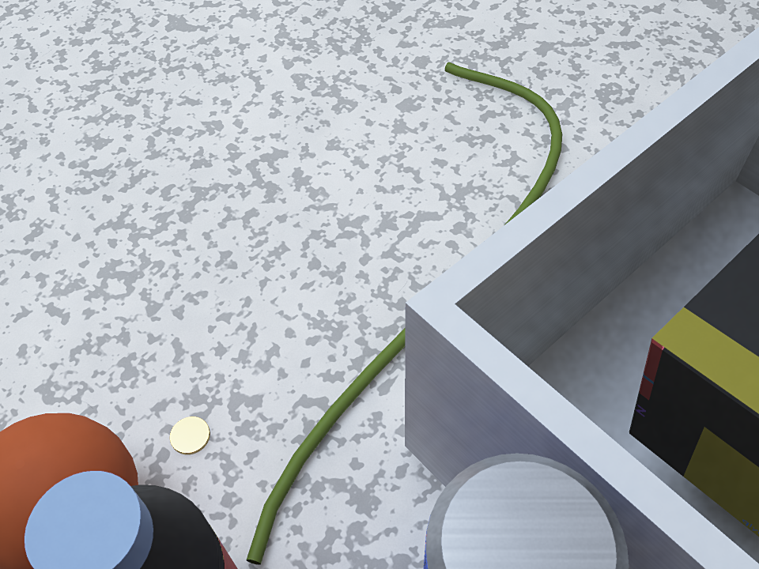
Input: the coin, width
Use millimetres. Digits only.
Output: 18
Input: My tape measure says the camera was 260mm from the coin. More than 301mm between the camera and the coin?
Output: no
